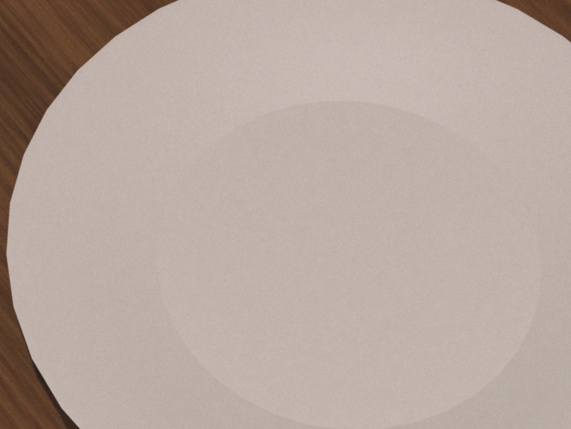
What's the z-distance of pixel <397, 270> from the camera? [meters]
0.565m

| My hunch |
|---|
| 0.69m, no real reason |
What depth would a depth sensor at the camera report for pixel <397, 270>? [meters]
0.565m

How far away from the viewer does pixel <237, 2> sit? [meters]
0.607m

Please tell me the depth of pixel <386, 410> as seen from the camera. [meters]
0.535m

